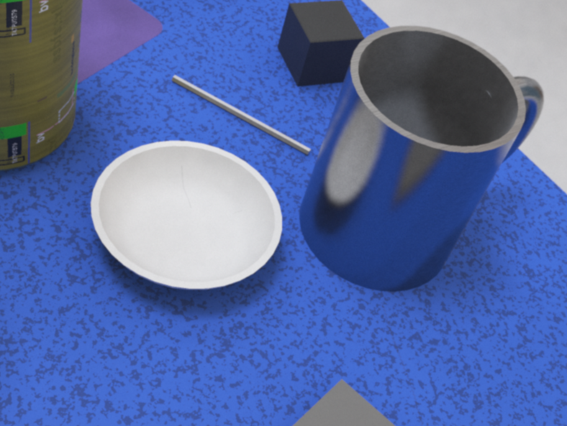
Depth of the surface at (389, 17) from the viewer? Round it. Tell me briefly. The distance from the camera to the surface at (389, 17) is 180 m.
That 180 m doesn't fit this picture. I'd estimate 178 centimetres.
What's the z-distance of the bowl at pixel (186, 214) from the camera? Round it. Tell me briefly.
Roughly 40 centimetres from the viewpoint.
